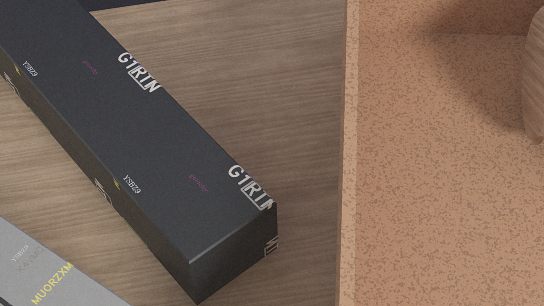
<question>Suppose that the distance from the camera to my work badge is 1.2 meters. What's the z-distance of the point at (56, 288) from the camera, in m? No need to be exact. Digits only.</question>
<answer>0.31</answer>
